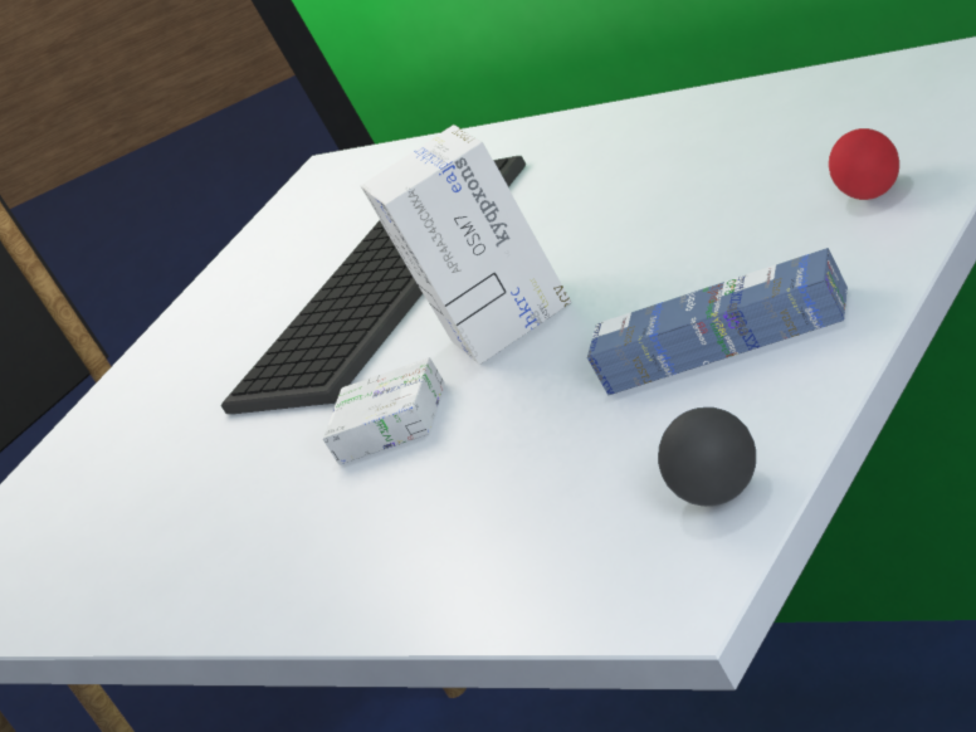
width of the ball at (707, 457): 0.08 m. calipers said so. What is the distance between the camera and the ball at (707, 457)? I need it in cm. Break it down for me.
Real size ≈ 8.0 cm (as stated)
Edge pixels: (672, 421), (741, 491)
Size in the image = sqrt((741 - 672)^2 + (491 - 421)^2) = 98 px
Focal length ≈ 2290 px
Depth = focal length * real size / size in the image = 2290 * 8.0 / 98 = 186.9 cm
